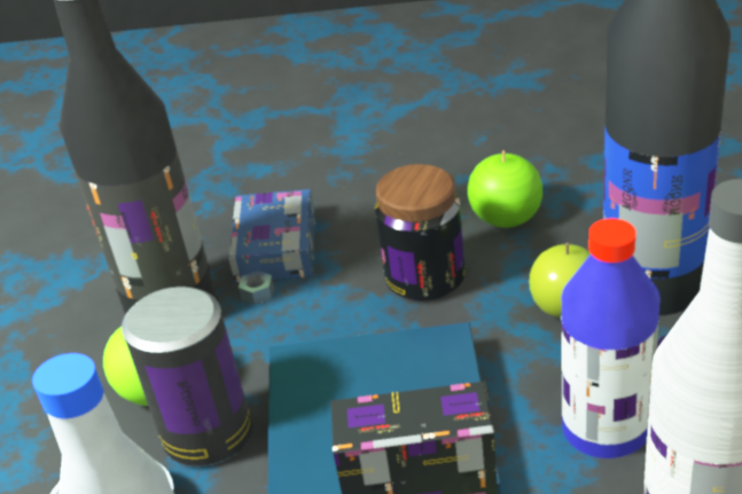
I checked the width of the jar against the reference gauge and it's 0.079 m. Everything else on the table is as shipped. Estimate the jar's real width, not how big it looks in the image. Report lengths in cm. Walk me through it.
True span ≈ 7.9 cm (as stated)
There's nothing to calculate: the width is 7.9 cm.
